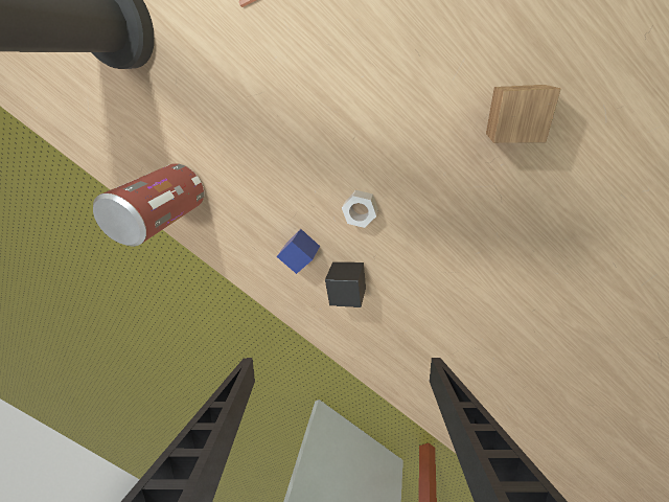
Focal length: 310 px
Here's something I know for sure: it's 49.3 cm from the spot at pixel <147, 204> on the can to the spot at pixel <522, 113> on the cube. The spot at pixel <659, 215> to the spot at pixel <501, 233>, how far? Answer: 18.8 cm
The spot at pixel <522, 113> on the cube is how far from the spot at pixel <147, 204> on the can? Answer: 49.3 cm
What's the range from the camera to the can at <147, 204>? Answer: 44.5 cm
